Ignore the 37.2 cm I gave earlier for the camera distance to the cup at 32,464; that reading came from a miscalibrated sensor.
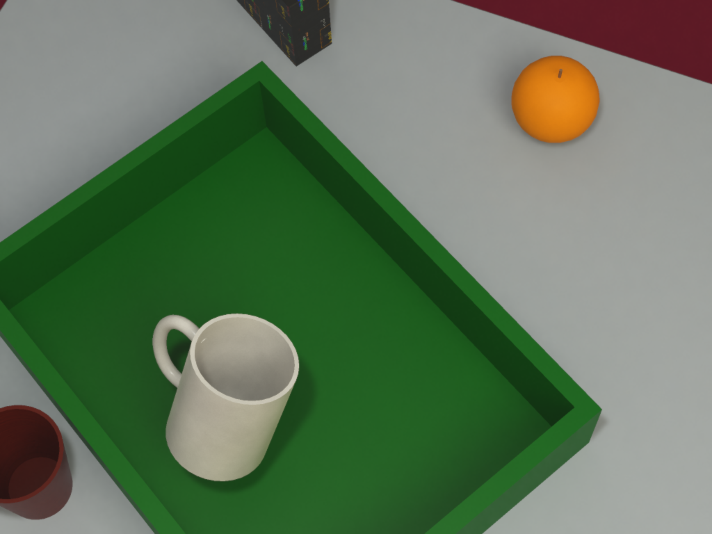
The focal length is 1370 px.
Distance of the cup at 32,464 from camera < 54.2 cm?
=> no
